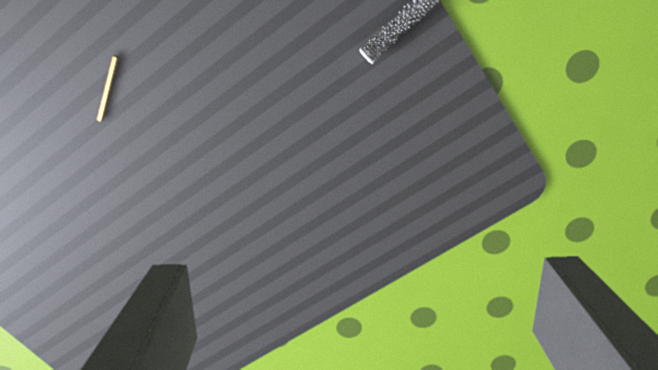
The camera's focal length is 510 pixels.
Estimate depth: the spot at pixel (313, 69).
315 millimetres
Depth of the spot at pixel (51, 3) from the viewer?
301 millimetres
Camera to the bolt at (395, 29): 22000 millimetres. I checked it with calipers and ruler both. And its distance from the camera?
About 292 millimetres, going by the photo. Is 22000 millimetres a typo?
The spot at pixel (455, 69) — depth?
313 millimetres
